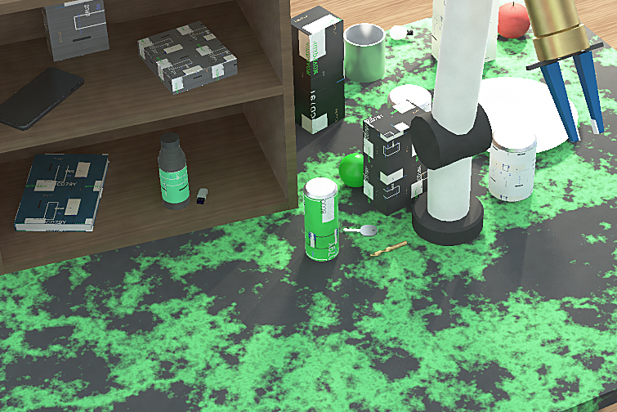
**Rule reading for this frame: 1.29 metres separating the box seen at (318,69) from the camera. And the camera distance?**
1.29 metres from the camera.

